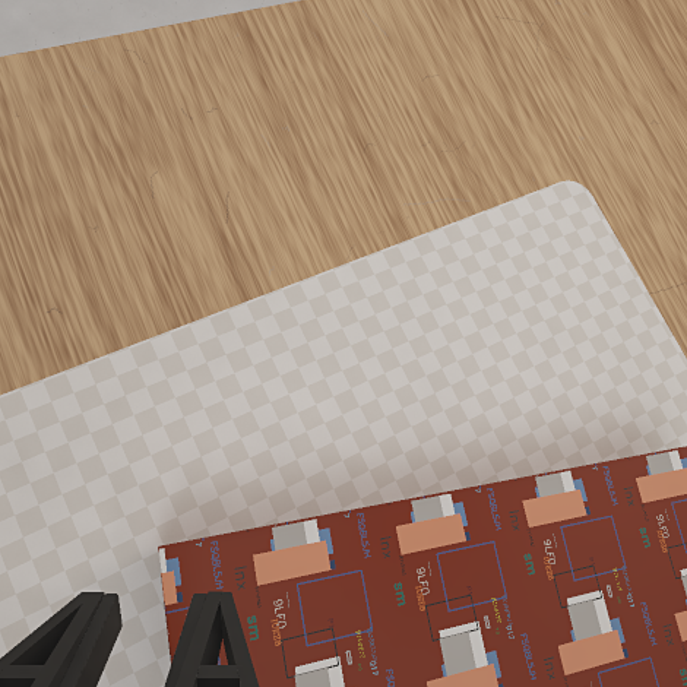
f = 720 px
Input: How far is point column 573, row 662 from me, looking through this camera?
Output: 26.5 cm
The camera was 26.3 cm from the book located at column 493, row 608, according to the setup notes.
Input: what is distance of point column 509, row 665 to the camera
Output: 25.9 cm
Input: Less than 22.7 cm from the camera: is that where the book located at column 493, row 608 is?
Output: No
